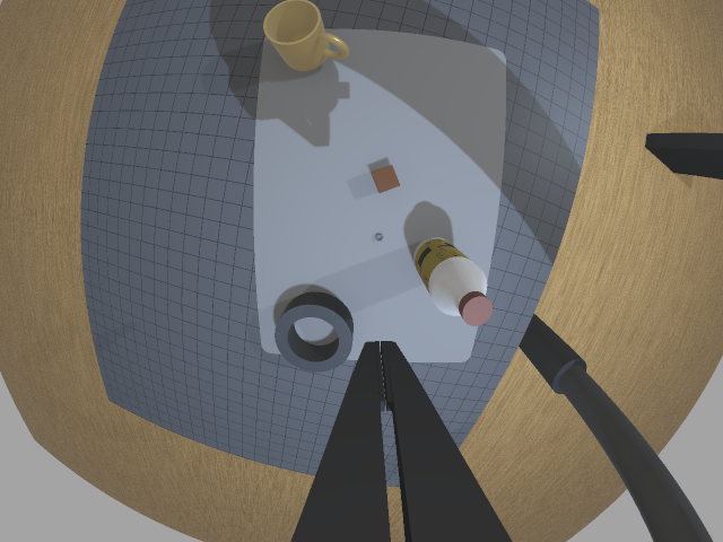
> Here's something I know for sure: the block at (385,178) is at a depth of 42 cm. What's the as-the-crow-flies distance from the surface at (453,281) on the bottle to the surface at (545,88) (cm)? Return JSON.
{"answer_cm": 40.5}
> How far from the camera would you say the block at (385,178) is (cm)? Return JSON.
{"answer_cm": 42}
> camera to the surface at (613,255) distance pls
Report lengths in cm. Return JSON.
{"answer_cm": 140.5}
